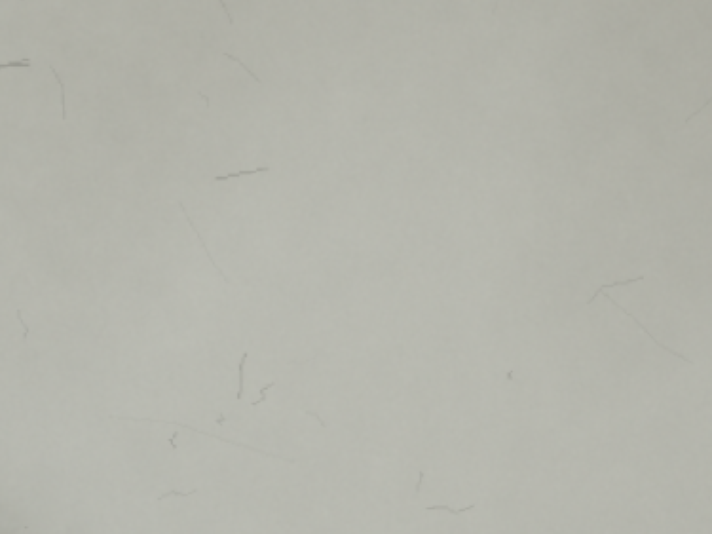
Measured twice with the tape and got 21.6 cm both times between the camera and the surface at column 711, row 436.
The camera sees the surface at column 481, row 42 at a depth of 18.9 cm.
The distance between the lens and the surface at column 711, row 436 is 21.6 cm.
